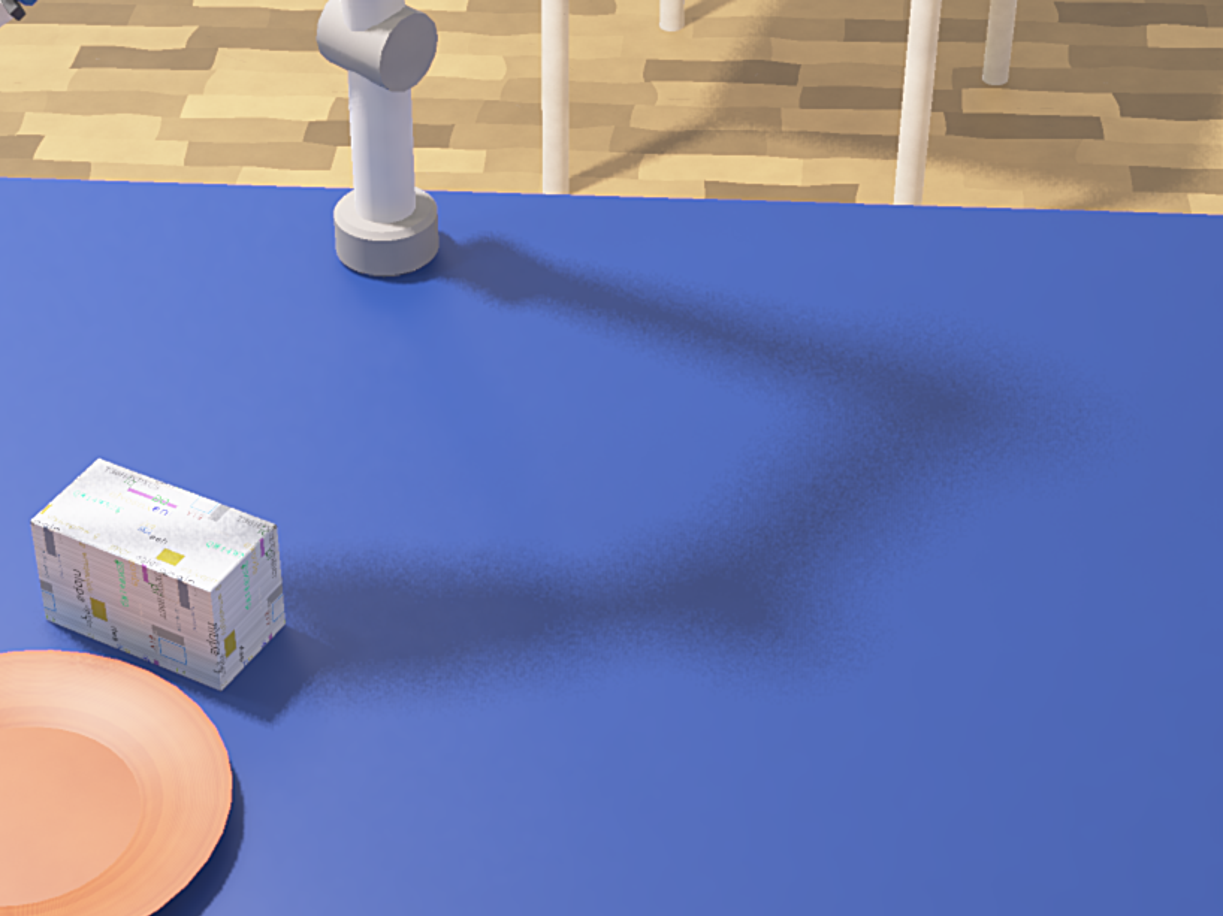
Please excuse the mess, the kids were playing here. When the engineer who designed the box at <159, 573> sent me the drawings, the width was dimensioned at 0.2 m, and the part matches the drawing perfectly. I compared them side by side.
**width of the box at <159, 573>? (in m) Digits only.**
0.2

